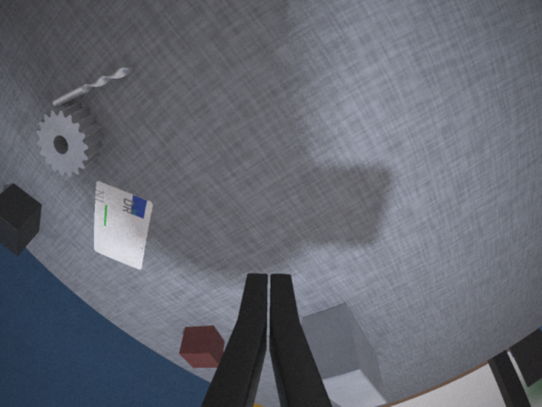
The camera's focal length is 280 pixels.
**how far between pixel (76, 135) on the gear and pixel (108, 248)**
12.5 cm

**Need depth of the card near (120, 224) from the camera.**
22.5 cm

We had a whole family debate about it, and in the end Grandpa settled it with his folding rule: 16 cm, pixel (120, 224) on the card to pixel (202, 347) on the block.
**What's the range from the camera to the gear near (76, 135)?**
15.8 cm

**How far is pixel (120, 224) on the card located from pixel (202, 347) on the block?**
16 cm

